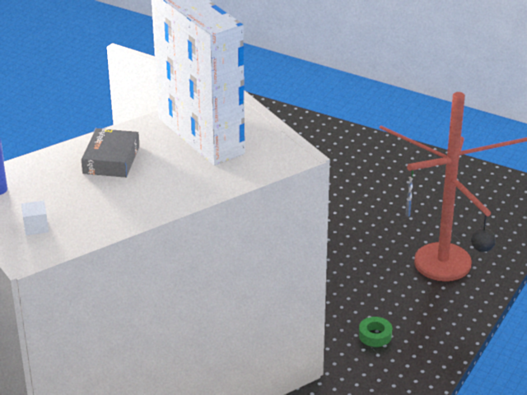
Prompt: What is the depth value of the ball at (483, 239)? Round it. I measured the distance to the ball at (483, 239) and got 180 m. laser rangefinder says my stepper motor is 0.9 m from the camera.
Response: I think there's been a mix-up: it looks like 2.3 m, not 180 m.

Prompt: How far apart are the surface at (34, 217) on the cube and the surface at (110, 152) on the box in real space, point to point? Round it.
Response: About 0.2 m.

